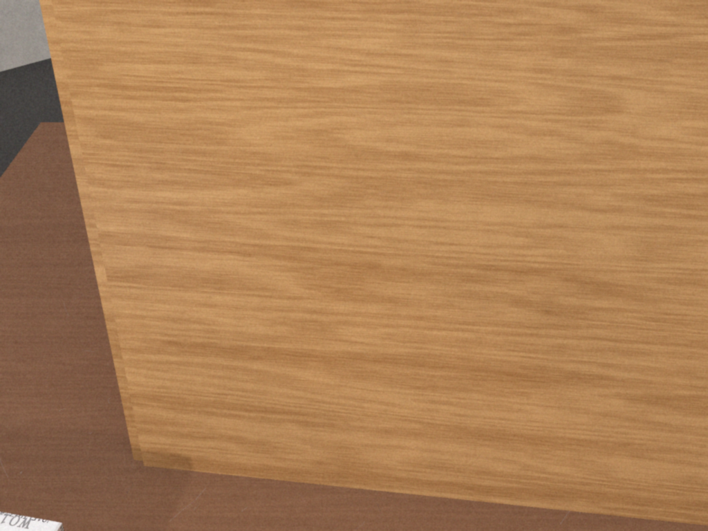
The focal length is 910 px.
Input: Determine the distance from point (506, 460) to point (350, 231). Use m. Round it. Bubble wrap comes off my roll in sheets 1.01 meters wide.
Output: Approximately 0.15 meters.
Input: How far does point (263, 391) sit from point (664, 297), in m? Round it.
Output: Approximately 0.19 meters.
